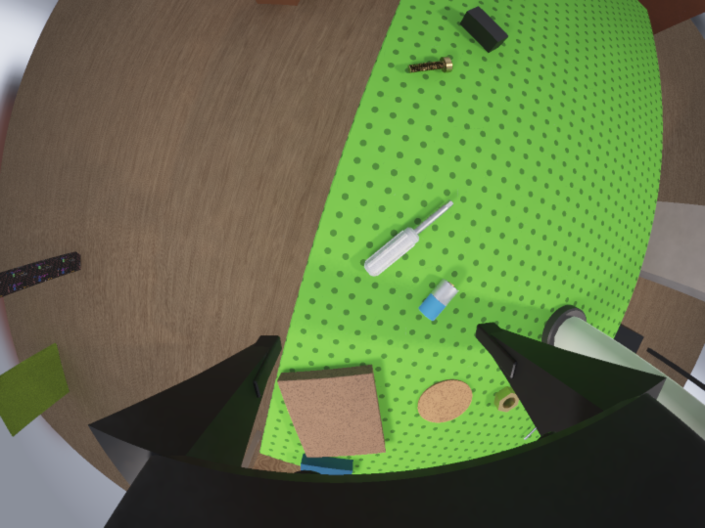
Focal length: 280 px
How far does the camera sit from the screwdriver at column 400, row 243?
It's roughly 0.315 metres from the lens.
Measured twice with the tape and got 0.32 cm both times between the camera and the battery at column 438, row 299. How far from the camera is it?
Roughly 0.324 metres. The 0.32 cm figure must have the wrong number or unit.
